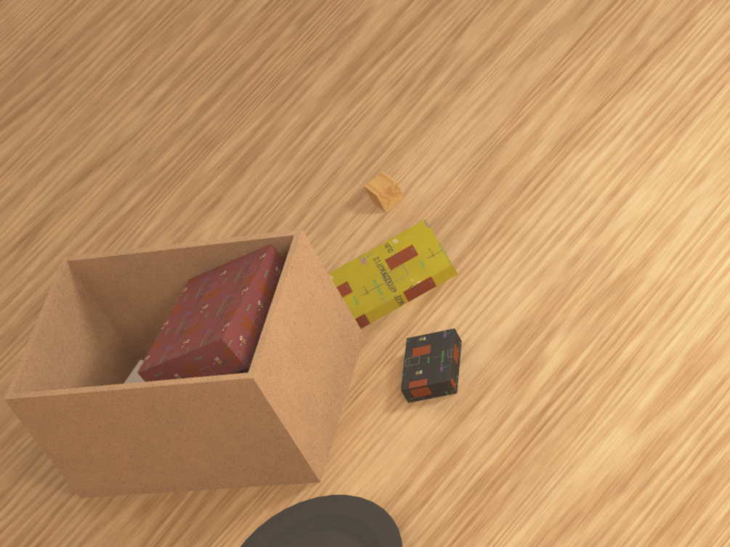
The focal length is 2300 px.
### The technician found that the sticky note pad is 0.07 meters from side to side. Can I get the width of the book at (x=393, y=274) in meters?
The book at (x=393, y=274): about 0.16 meters.

